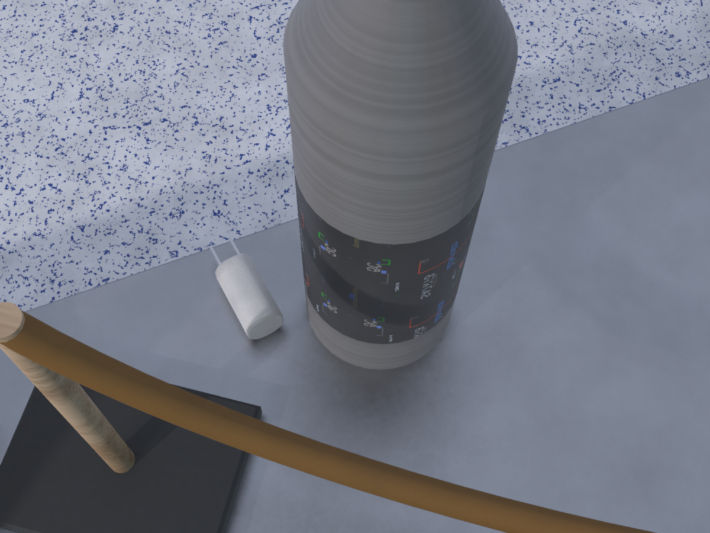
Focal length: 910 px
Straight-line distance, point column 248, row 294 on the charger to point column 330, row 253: 11.7 centimeters.
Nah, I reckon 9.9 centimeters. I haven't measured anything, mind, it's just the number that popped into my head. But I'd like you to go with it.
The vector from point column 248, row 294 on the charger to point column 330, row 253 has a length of 11.7 centimeters.
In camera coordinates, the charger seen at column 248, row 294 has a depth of 52 centimeters.
